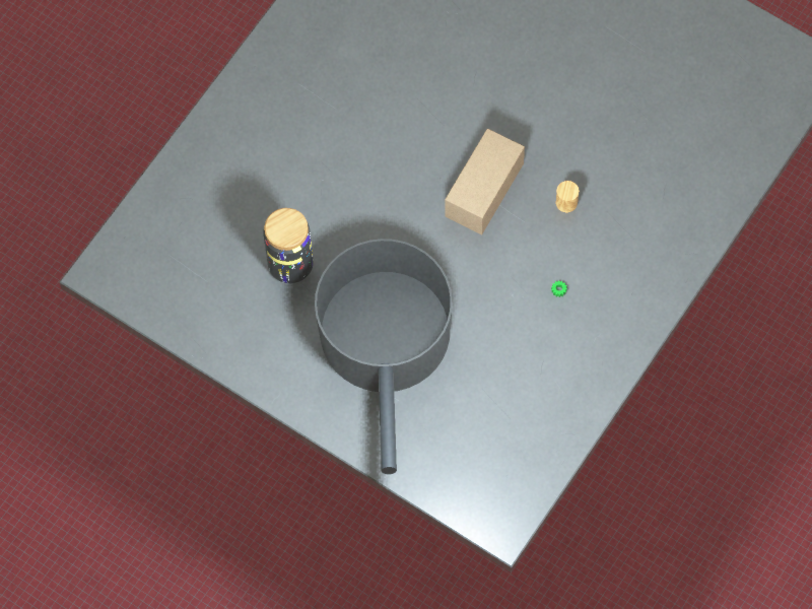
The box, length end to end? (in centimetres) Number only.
15
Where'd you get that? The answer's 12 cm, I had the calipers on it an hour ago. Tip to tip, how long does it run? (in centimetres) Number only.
12
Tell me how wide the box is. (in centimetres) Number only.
6
